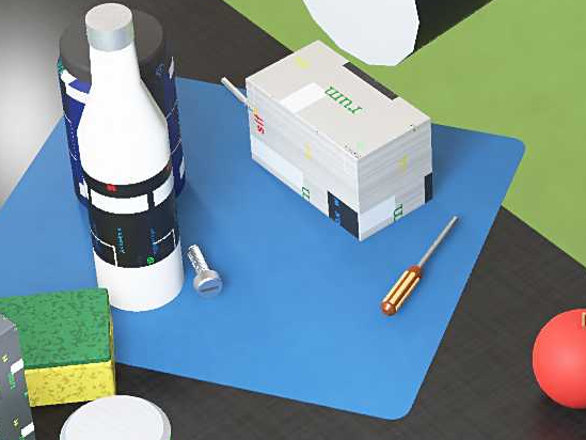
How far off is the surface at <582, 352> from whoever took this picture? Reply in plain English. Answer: Estimated at 1.69 m.
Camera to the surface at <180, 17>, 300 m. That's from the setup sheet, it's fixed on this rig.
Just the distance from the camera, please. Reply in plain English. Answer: 300 m can't be right. It looks like about 2.08 m.
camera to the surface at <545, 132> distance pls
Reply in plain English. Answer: Somewhere near 2.97 m.
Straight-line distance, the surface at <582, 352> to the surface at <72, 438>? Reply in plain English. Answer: ~0.34 m
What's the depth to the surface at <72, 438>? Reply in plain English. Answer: 1.57 m.
